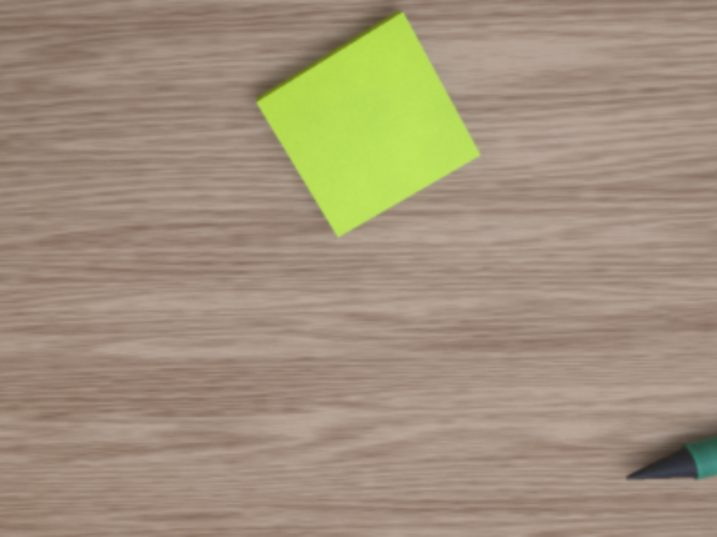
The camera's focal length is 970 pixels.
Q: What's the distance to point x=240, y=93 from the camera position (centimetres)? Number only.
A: 36.7
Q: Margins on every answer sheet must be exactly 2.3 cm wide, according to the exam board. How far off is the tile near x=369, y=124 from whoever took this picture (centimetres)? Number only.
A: 36.8
